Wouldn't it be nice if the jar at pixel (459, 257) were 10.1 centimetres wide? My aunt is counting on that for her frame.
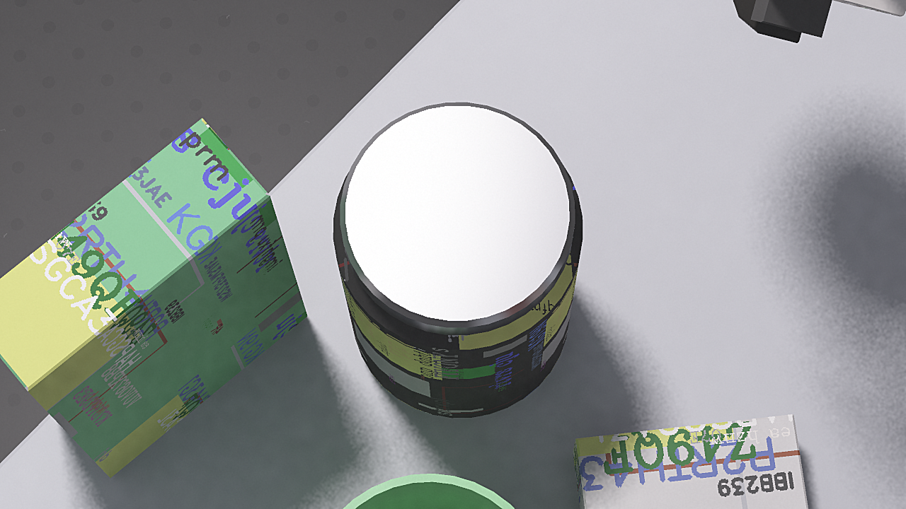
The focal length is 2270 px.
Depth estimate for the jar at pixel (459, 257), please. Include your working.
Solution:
Physical size ≈ 8.4 cm
Edge pixels: (333, 239), (575, 279)
Size in the image = √((575 - 333)² + (279 - 239)²) = 245 px
Distance from the camera = focal length · physical size / size in the image = 2270 · 8.4 / 245 = 77.8 cm
